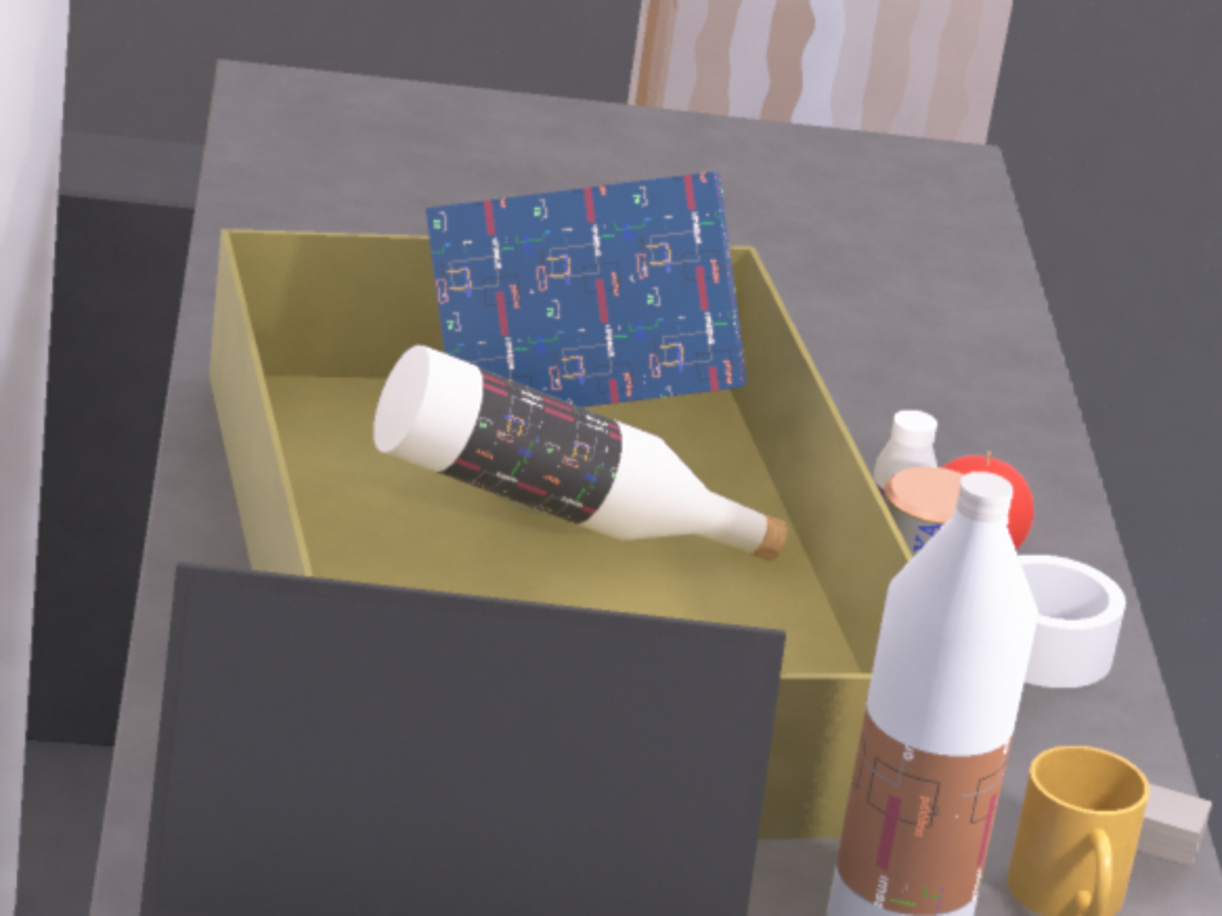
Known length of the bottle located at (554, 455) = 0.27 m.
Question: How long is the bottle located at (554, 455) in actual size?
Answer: 0.27 m

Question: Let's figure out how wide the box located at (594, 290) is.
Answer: around 0.18 m

